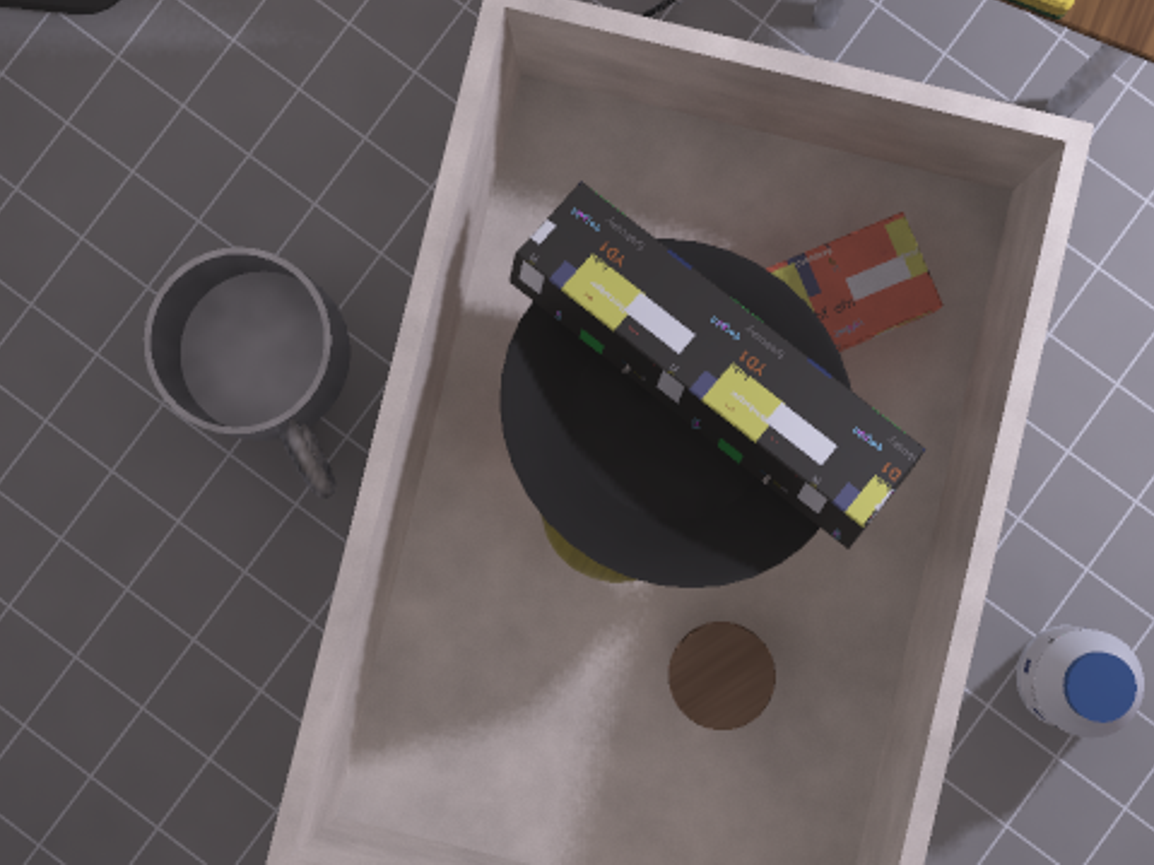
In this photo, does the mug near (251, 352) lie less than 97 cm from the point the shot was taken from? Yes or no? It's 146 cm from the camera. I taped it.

No

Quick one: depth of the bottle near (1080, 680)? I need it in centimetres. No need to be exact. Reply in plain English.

The range from the camera to the bottle near (1080, 680) is 134 cm.

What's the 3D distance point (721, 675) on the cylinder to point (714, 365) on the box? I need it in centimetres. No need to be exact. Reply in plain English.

Between point (721, 675) on the cylinder and point (714, 365) on the box, the distance is 21 cm.

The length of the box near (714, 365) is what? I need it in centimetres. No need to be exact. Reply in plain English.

The true length of the box near (714, 365), not its pixel size, is 21 cm.

